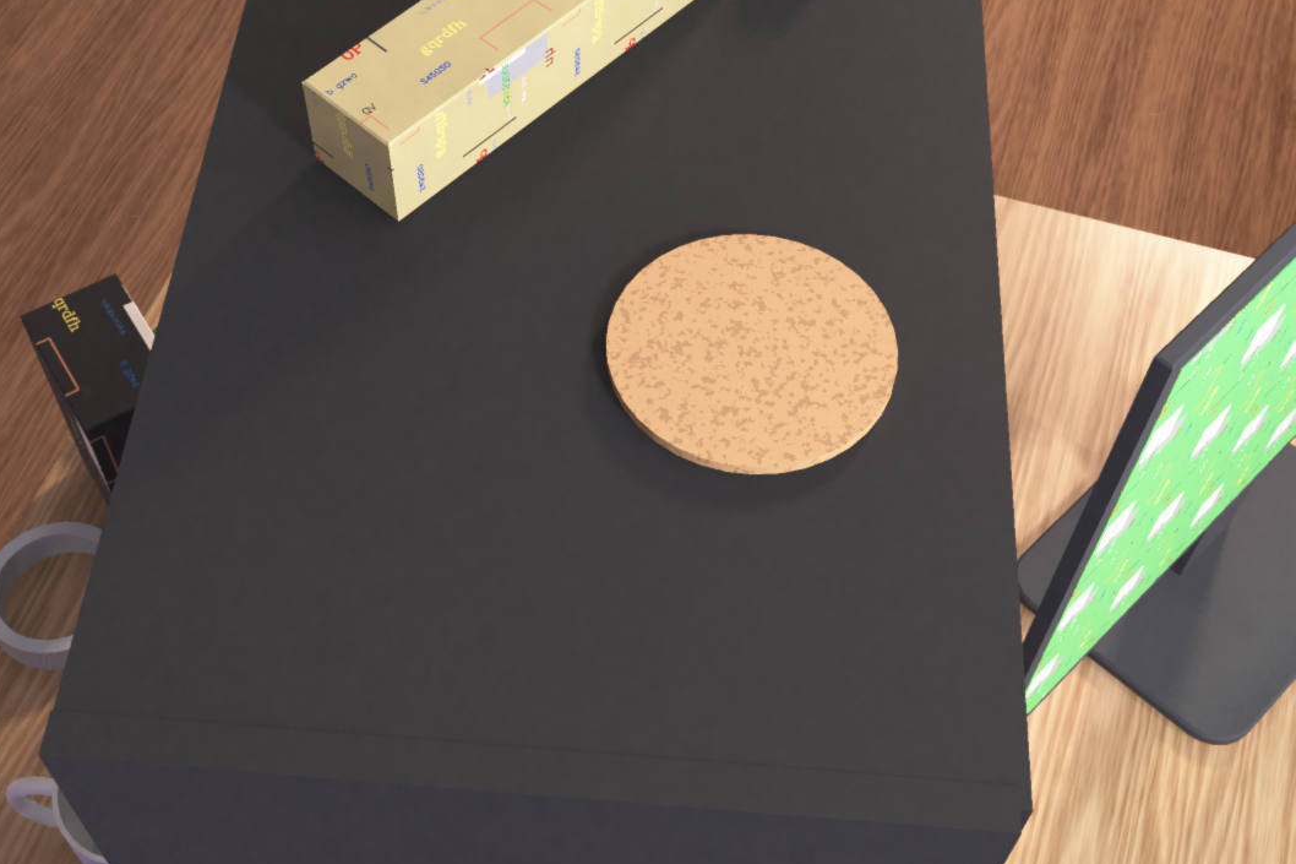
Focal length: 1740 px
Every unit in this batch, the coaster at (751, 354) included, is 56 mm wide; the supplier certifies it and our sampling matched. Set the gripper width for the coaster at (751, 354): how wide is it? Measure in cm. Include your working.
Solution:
True span = 5.6 cm (your figure)
There's nothing to calculate: the width is 5.6 cm.
